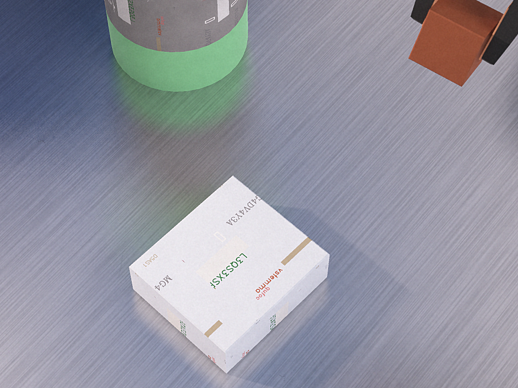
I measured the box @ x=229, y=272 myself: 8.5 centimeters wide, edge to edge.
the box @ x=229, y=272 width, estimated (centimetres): 8.5
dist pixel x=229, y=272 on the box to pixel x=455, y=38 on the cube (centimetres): 22.2
